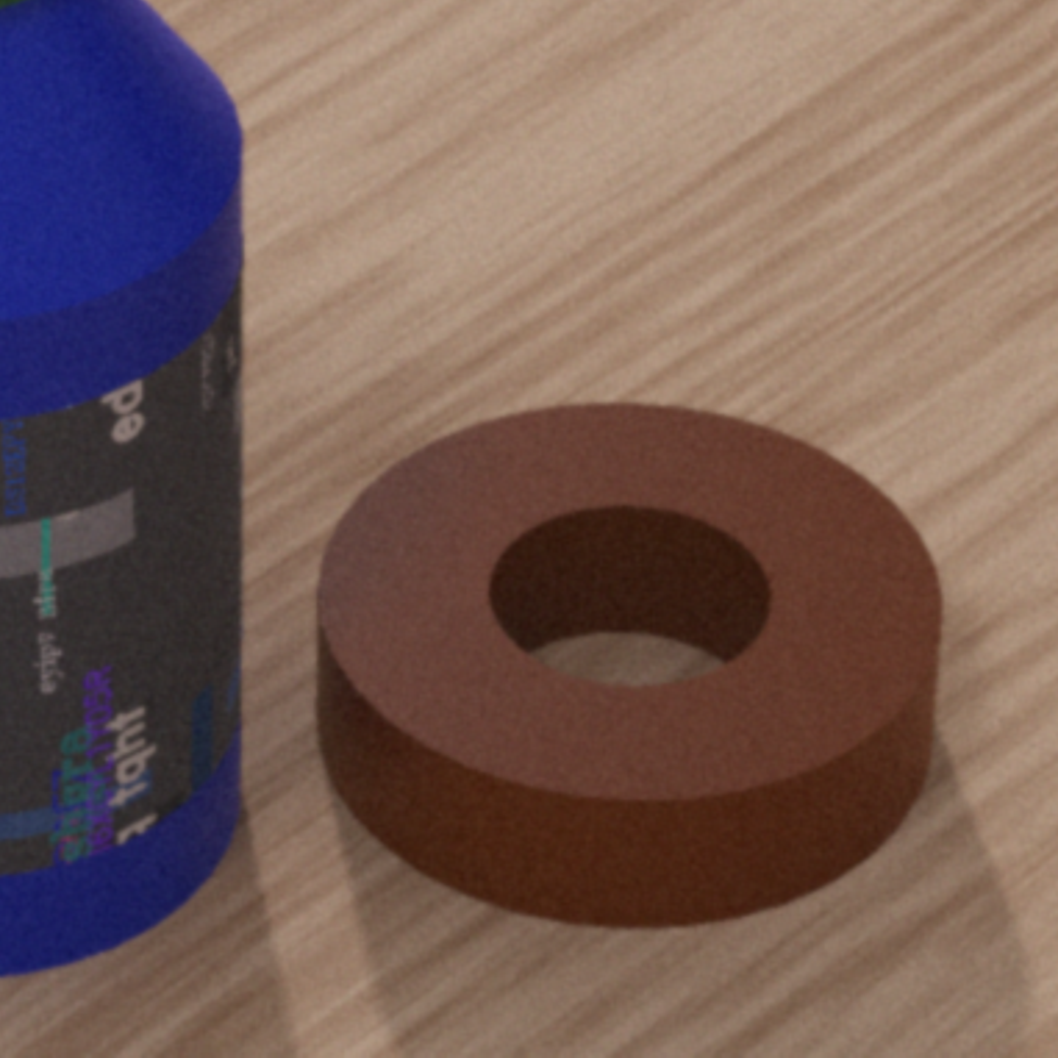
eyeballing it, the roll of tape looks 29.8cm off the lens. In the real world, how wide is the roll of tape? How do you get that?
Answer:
Depth ≈ 77.2 cm
Edge pixels: (317, 666), (937, 666)
Size in pixels = 937 - 317 = 620 px
Focal length ≈ 6900 px
Physical size = depth * size in pixels / focal length = 77.2 * 620 / 6900 = 6.9 cm
